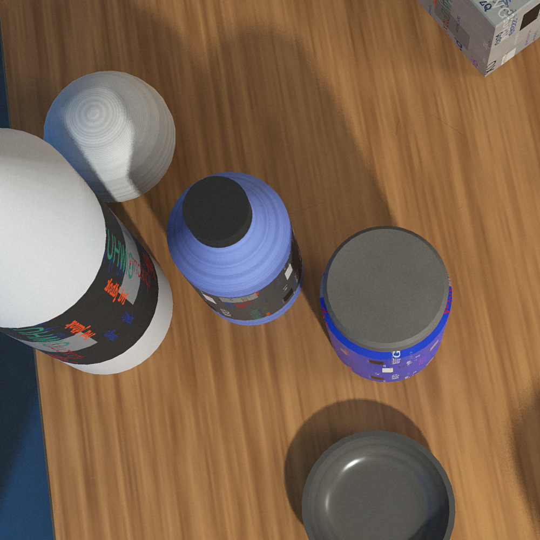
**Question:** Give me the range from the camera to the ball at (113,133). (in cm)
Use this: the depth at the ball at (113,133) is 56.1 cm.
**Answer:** 56.1 cm.

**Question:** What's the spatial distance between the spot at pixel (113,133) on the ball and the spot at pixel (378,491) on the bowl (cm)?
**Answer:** 23.2 cm.

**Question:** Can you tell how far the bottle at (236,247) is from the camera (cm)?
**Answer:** 49.5 cm.

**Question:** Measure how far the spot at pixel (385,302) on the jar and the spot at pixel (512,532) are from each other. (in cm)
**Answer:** 16.1 cm.

